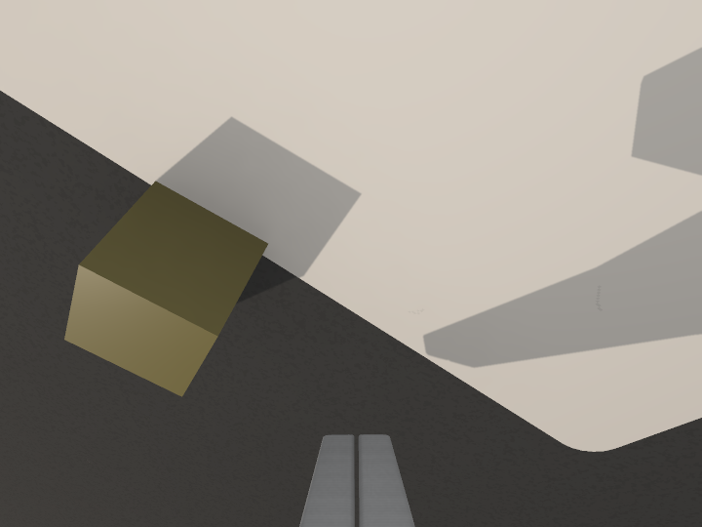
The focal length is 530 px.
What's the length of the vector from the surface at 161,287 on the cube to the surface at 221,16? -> 4.5 cm.
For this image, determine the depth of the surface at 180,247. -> 9.9 cm.
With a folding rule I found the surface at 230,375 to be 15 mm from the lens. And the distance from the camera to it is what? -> It looks closer to 14.9 cm, so I'd double-check that 15 mm.
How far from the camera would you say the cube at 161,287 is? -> 9.2 cm.
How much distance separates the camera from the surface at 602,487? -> 14.3 cm.
